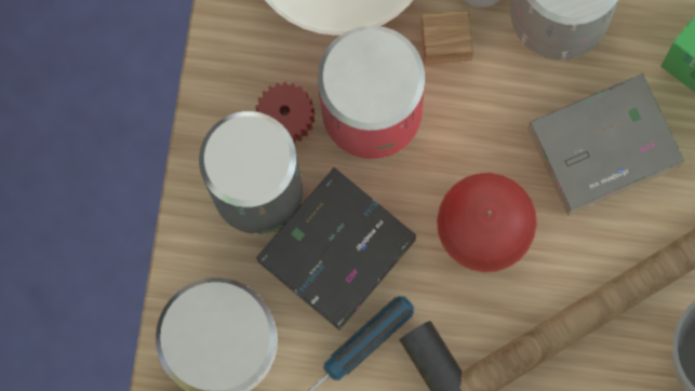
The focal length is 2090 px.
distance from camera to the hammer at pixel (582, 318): 1.49m.
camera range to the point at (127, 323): 2.47m.
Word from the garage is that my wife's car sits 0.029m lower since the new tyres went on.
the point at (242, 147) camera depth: 1.42m.
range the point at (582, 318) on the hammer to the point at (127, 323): 1.07m.
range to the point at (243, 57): 1.55m.
